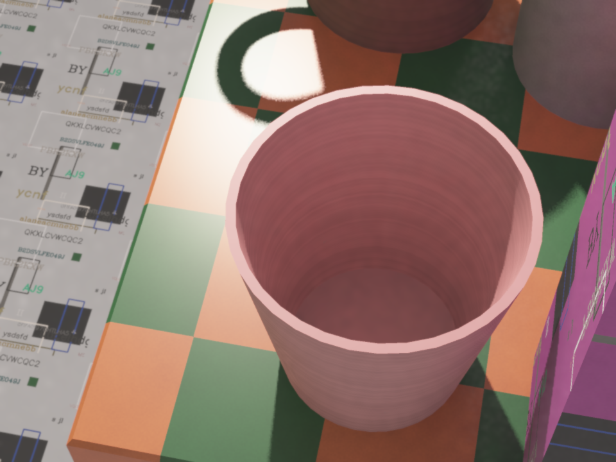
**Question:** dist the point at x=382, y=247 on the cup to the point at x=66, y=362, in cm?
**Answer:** ~100.8 cm

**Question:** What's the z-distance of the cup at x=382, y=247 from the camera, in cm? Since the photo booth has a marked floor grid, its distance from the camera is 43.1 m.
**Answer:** It looks closer to 43.1 cm, so I'd double-check that 43.1 m.

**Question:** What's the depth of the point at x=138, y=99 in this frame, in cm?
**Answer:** About 157.9 cm.

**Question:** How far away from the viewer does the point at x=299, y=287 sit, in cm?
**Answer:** It's roughly 42.7 cm from the lens.

